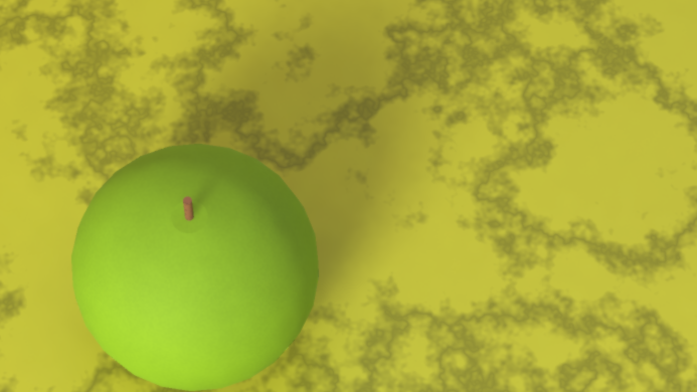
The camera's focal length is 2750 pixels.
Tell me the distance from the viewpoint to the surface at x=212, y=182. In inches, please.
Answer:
30.4 inches
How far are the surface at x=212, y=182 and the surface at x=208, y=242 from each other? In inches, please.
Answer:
0.8 inches
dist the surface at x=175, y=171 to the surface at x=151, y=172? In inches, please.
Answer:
0.3 inches
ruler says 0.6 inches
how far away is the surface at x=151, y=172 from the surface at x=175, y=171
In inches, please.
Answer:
0.6 inches
